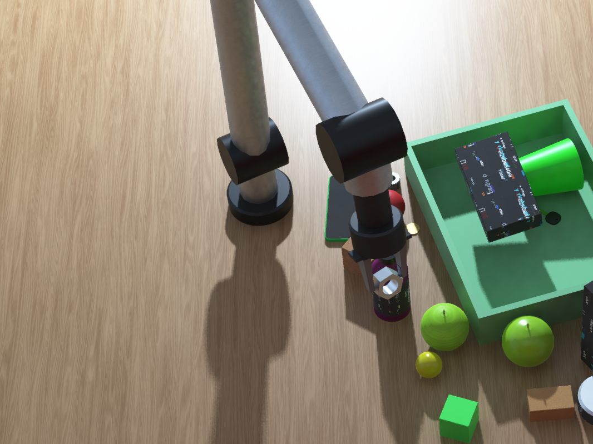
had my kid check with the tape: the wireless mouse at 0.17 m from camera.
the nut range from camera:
2.7 m
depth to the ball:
3 m
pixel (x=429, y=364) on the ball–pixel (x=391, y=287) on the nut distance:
0.3 m
